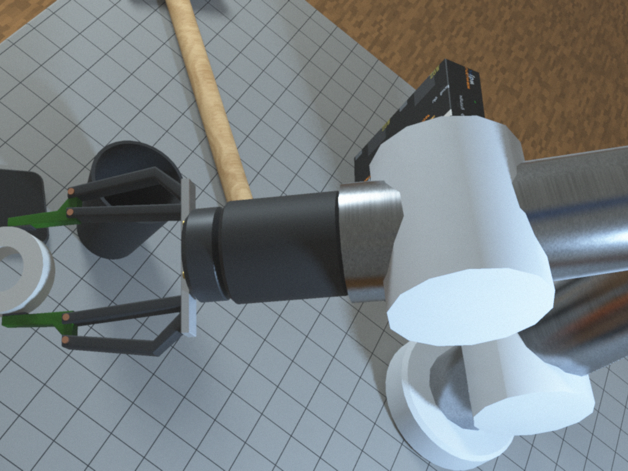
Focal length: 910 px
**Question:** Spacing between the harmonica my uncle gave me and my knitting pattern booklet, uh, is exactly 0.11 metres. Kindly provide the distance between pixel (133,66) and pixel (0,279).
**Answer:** approximately 0.282 metres

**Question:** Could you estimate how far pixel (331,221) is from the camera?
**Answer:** approximately 0.556 metres

